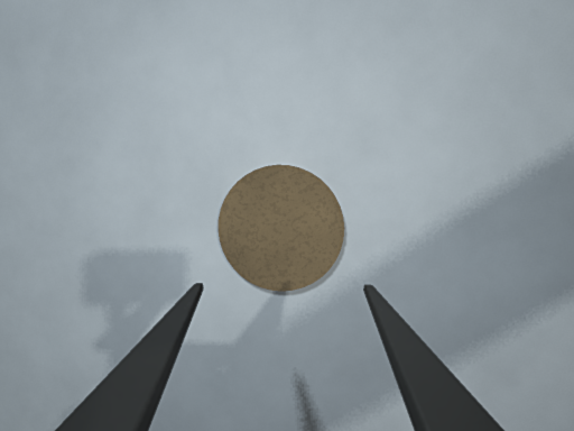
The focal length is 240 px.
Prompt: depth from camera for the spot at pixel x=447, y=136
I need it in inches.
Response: The spot at pixel x=447, y=136 is at a depth of 6.7 inches.

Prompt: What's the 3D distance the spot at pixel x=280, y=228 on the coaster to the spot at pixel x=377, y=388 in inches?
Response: In the real scene, the spot at pixel x=280, y=228 on the coaster and the spot at pixel x=377, y=388 are separated by 5.8 inches, point to point.

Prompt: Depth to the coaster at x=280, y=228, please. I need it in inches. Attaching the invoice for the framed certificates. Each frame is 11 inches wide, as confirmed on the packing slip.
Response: The depth at the coaster at x=280, y=228 is 7.2 inches.

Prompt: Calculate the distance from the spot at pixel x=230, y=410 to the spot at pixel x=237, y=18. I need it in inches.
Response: The direct distance between the spot at pixel x=230, y=410 and the spot at pixel x=237, y=18 works out to 12.2 inches.

